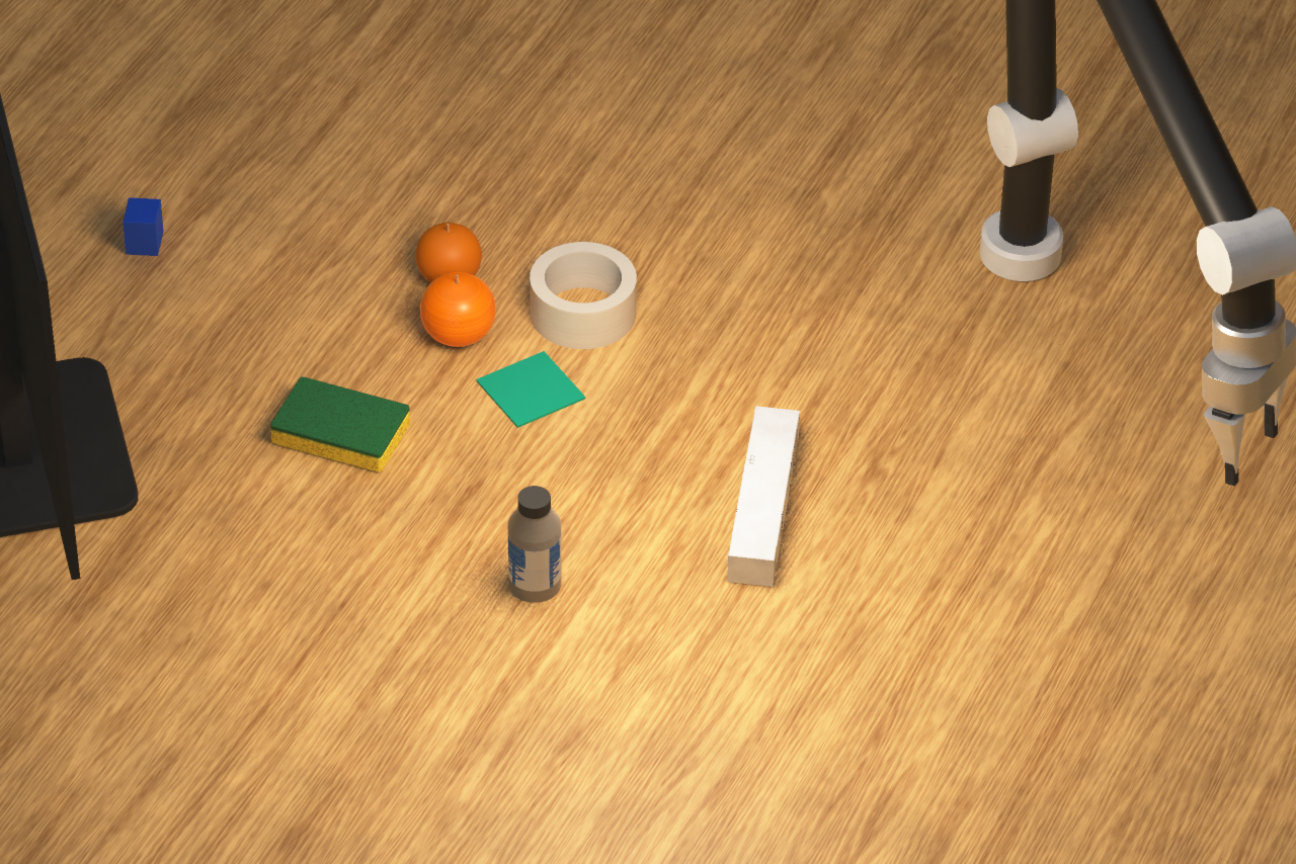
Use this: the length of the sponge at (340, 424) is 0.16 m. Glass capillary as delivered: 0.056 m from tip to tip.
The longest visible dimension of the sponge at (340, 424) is 0.16 m.
